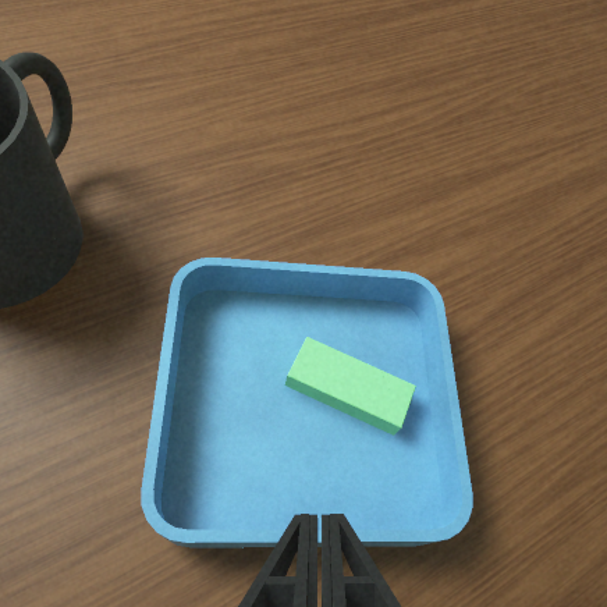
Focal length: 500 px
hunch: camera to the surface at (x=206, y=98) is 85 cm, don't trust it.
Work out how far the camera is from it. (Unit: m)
approximately 0.365 meters

